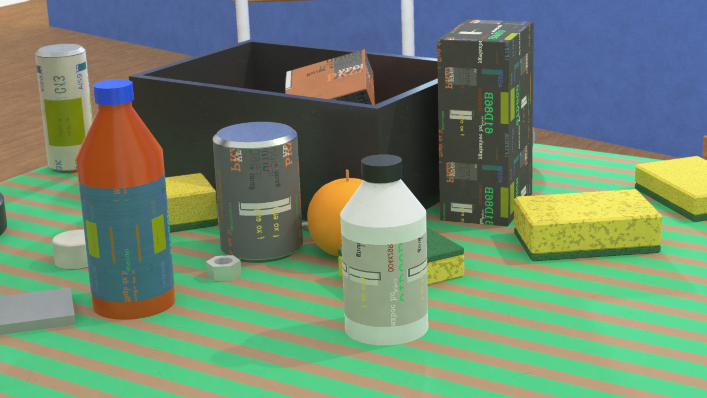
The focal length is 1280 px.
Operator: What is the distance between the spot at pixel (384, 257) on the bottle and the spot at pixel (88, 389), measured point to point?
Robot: I'd say 231mm.
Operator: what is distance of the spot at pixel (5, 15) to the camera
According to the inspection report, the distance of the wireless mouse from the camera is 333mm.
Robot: Maybe 6637mm.
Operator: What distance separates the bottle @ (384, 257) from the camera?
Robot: About 933mm from the camera.
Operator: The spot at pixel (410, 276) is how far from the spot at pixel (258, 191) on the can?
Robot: Estimated: 210mm.
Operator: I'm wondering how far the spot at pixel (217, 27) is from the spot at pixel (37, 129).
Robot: Straight line: 1135mm.
